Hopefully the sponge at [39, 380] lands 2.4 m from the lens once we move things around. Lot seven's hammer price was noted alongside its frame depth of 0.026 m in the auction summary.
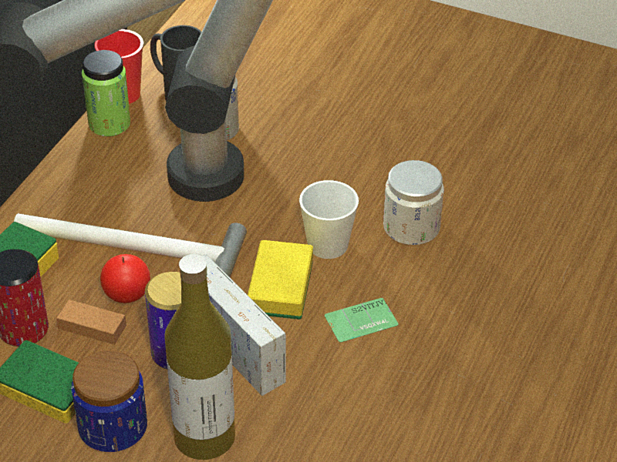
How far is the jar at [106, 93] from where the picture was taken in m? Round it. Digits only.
2.2
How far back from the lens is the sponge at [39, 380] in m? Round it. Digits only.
1.8
